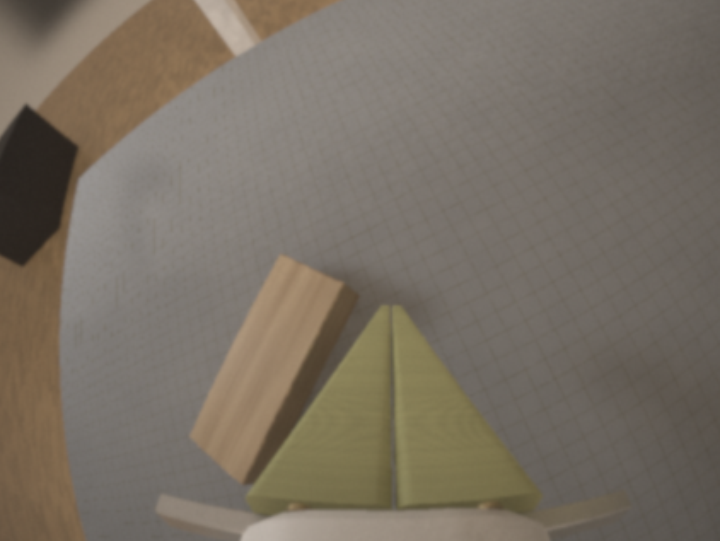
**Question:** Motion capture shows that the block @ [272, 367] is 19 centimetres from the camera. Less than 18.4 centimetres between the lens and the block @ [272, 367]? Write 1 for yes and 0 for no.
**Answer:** 0

